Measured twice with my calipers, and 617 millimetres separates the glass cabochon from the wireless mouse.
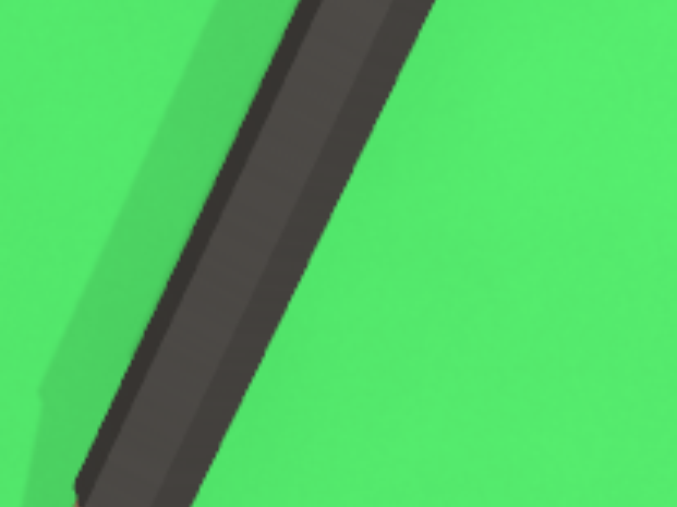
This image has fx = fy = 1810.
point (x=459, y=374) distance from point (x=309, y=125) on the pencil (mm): 27
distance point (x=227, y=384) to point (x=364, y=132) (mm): 24
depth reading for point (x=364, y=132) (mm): 150
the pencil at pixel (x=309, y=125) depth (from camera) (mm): 147
